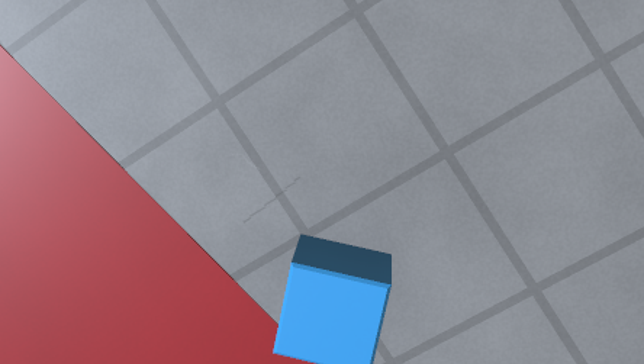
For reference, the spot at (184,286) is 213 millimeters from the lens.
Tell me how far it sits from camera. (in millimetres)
That's 213mm.
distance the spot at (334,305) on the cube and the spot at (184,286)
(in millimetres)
45mm
